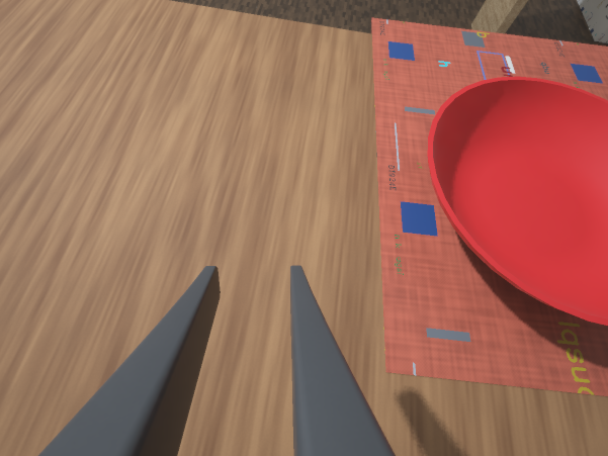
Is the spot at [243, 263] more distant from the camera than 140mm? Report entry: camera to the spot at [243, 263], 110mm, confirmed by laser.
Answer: No
